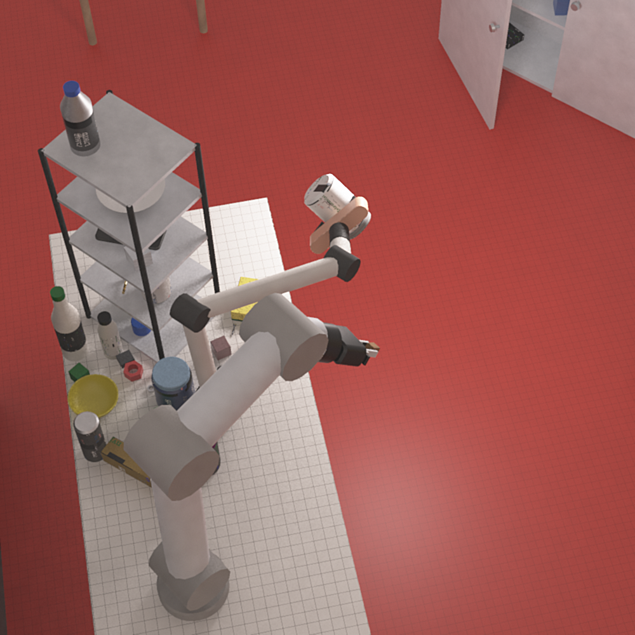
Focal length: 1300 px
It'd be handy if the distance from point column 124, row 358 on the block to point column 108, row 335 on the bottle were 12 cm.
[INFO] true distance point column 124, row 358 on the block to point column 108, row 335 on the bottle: 9 cm.
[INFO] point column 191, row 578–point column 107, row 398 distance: 55 cm.
